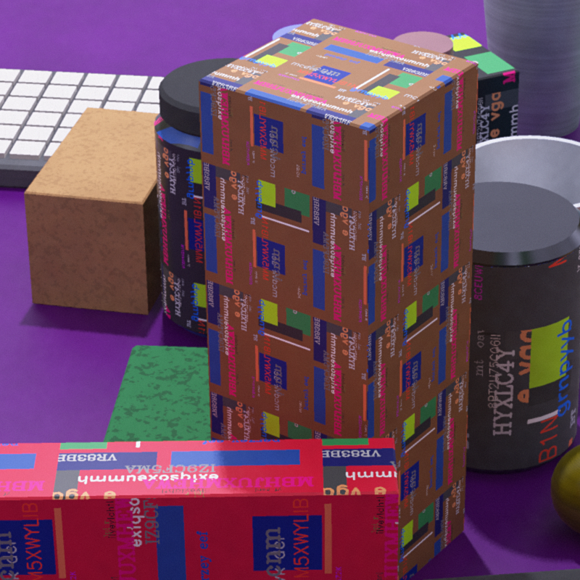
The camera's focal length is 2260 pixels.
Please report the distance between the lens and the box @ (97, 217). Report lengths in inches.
42.7 inches.
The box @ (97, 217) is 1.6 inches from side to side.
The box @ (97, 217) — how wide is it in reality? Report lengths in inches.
1.6 inches.
